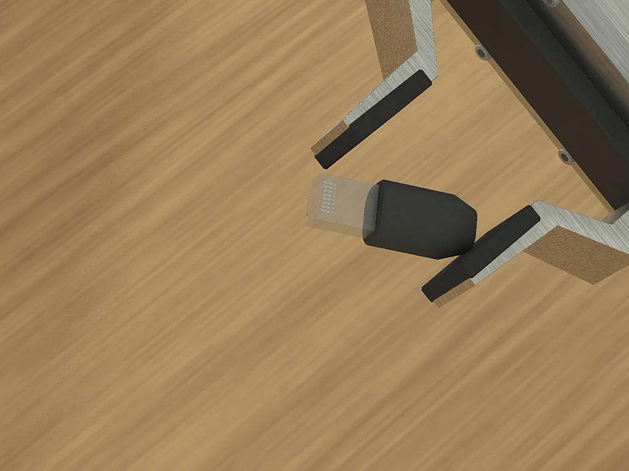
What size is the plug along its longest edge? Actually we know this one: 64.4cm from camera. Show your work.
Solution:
Depth ≈ 64.4 cm (given)
Opposite edges: (307, 197), (475, 233)
Apparent size = √((475 - 307)² + (233 - 197)²) = 172 px
Focal length ≈ 2710 px
Real size = depth × apparent size / focal length = 64.4 × 172 / 2710 = 4.1 cm
